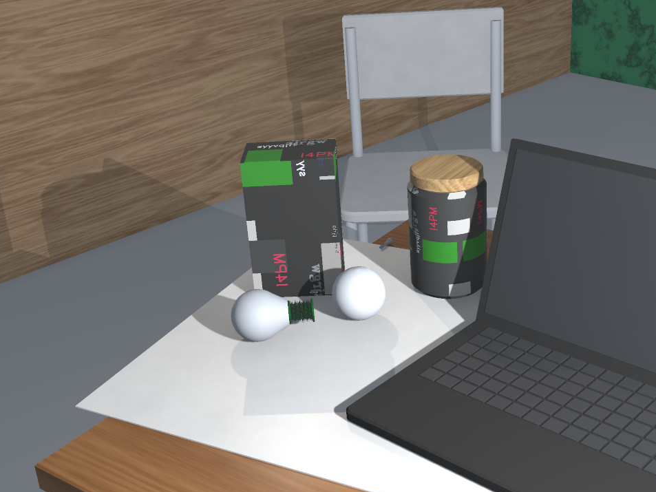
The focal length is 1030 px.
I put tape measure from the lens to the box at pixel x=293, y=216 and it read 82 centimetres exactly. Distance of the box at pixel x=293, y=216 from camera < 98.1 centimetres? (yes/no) yes
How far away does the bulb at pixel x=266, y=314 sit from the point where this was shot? about 76.8 centimetres
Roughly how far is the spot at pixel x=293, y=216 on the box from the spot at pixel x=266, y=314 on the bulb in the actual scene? about 9.3 centimetres
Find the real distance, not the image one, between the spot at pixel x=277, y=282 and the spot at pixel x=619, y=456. about 32.9 centimetres
